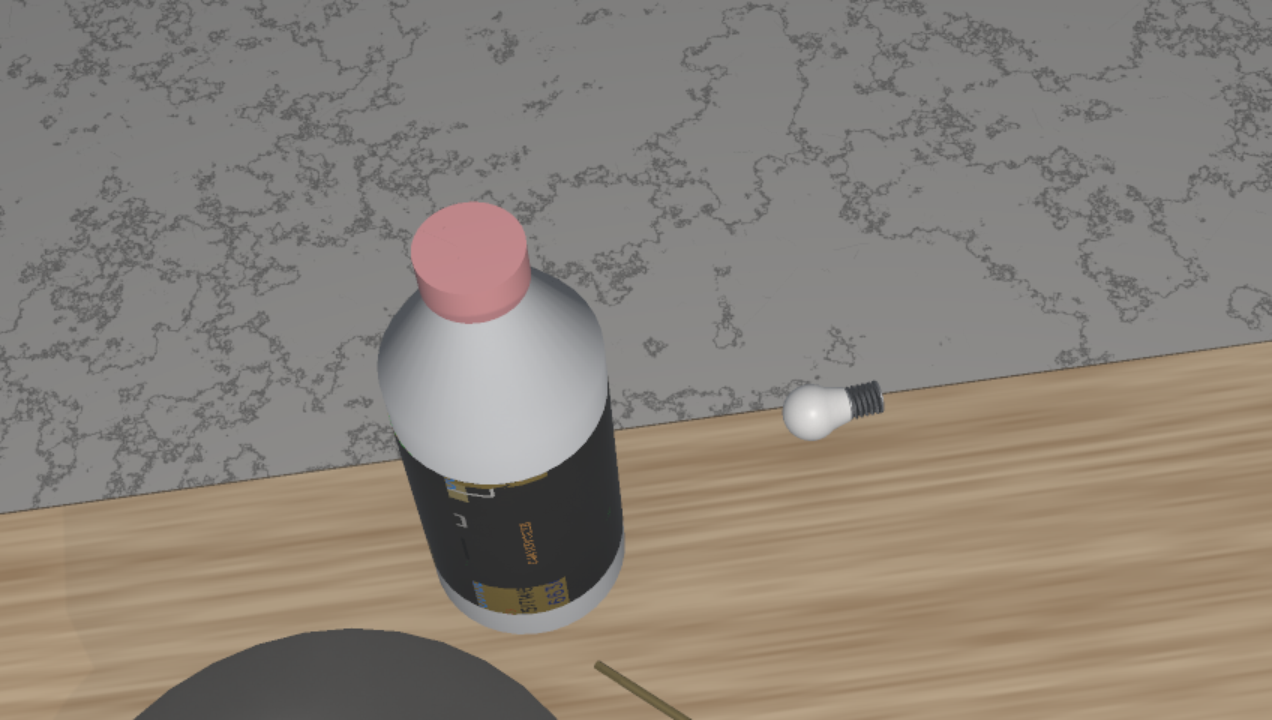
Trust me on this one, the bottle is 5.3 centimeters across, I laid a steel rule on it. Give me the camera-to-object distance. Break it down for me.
Physical size = 5.3 cm (given)
Edge pixels: (400, 448), (608, 386)
Size in the image = √((608 − 400)² + (448 − 386)²) = 217 px
Focal length ≈ 1750 px
Distance = focal length × physical size / size in the image = 1750 × 5.3 / 217 = 42.7 cm
